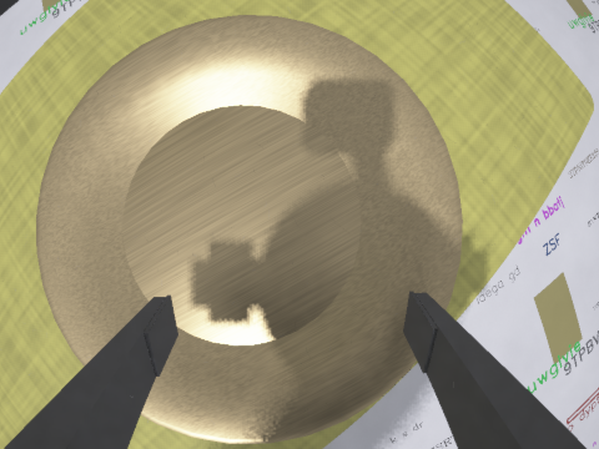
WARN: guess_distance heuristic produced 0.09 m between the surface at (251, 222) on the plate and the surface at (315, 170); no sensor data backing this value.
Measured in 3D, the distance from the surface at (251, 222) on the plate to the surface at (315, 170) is 0.039 m.
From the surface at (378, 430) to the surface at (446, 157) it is 0.143 m.
